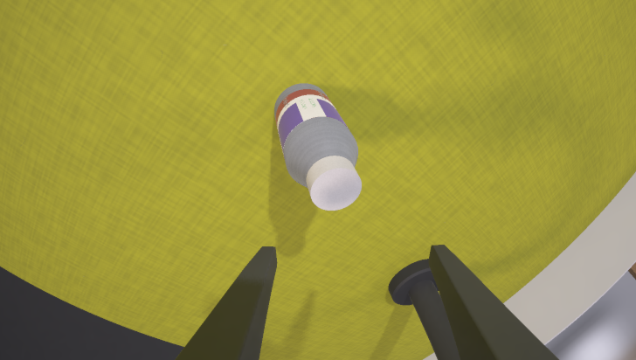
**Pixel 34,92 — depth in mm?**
206 mm

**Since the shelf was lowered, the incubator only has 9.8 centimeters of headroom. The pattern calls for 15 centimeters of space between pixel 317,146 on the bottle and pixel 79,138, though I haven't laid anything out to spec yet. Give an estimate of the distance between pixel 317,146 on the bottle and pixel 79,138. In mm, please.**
221 mm

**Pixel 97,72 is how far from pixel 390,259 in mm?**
396 mm

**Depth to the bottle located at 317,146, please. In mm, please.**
193 mm

